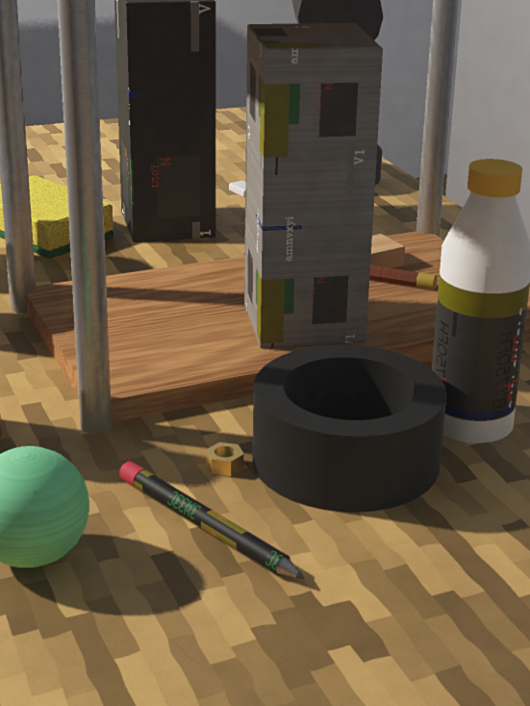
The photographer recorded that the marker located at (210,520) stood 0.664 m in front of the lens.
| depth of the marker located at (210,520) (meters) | 0.664 |
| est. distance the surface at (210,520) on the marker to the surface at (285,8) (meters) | 3.165 |
